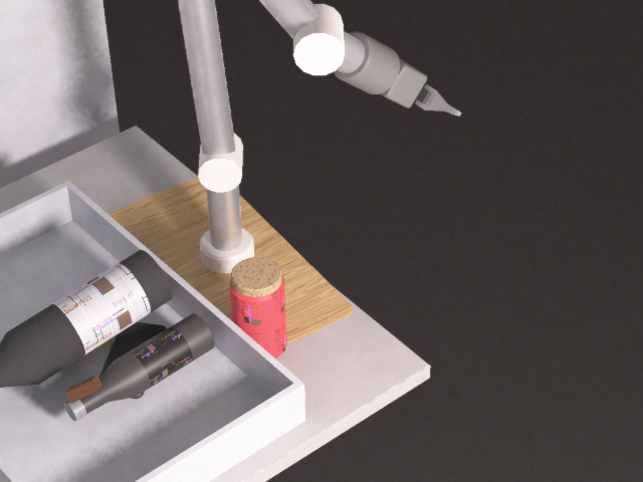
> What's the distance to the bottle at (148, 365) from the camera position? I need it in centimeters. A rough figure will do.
207 cm
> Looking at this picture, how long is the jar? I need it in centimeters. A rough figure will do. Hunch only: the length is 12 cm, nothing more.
13 cm
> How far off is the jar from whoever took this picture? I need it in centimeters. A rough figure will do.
208 cm
